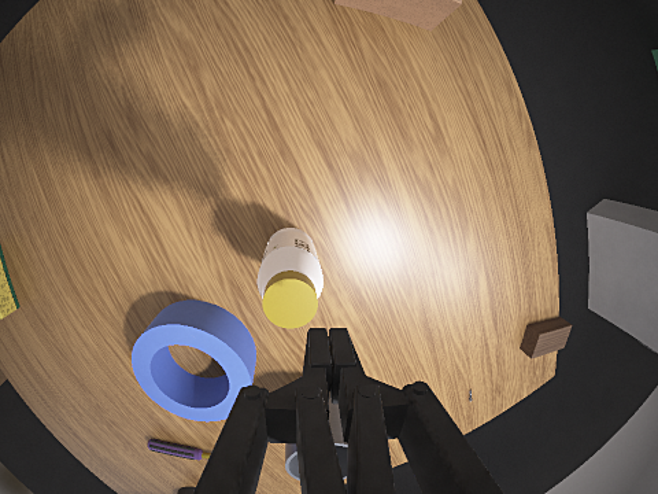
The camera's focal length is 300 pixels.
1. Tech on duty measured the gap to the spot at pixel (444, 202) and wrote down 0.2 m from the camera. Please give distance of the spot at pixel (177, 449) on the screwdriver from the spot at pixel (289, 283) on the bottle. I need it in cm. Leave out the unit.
25.6
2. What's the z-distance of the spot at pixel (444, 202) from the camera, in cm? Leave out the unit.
20
